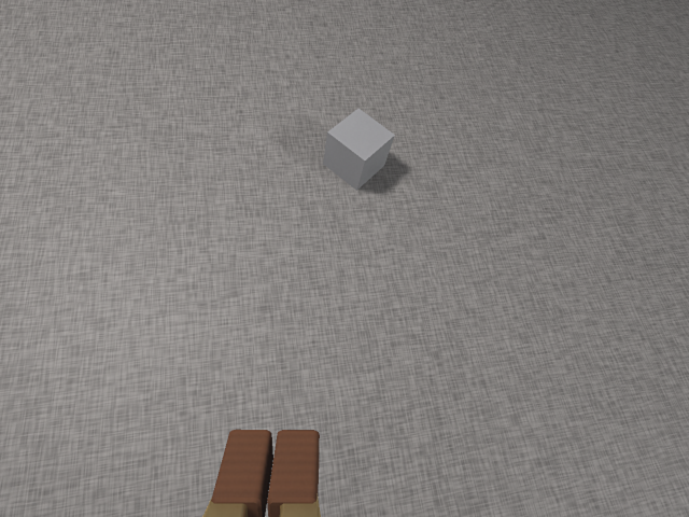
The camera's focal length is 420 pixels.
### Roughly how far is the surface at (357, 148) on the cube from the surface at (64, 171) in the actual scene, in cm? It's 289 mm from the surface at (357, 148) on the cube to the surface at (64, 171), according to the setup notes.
28.9 centimetres

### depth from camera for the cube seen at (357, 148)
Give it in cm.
41.5 centimetres

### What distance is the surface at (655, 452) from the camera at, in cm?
37.1 centimetres

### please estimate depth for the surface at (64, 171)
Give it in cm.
41.4 centimetres

